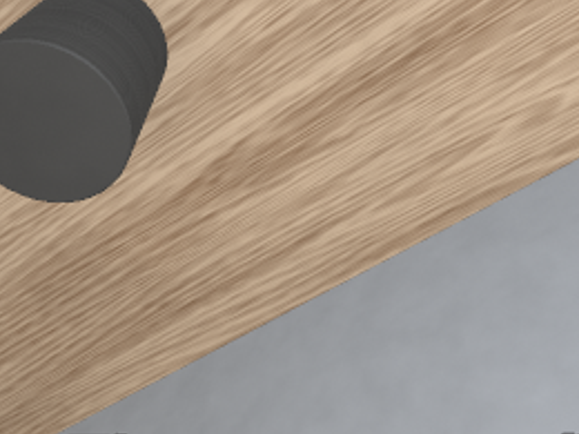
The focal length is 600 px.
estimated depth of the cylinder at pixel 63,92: 18 cm
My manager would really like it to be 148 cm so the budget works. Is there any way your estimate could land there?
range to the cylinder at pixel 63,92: 18 cm
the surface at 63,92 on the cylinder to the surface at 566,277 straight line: 63.7 cm
